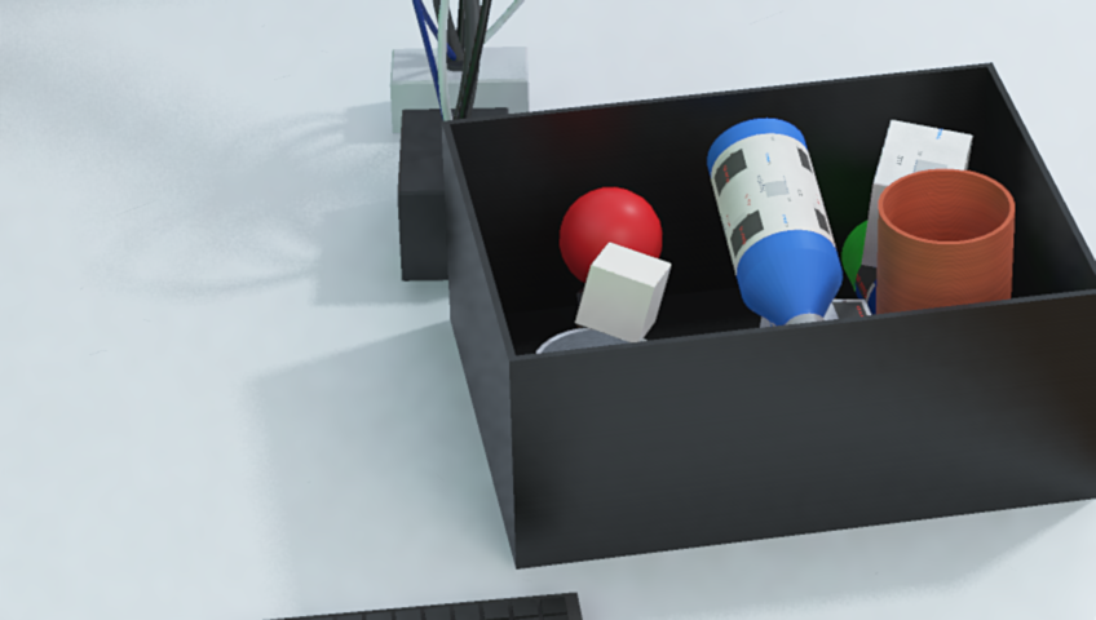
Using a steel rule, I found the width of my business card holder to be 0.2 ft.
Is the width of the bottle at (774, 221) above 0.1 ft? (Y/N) Y
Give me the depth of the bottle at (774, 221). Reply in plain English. I'd estimate 8.5 ft.
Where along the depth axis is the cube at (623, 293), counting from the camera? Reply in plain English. Approximately 8.4 ft.
